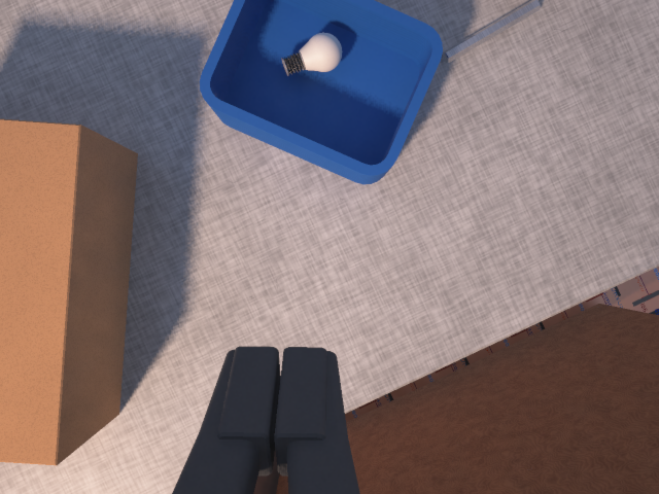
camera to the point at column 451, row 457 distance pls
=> Around 81 centimetres.
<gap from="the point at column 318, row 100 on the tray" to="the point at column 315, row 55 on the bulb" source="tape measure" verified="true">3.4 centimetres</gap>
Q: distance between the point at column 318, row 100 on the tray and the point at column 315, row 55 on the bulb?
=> I'll go with the given 3.4 centimetres.
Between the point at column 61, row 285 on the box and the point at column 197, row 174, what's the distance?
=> Straight line: 12.9 centimetres.
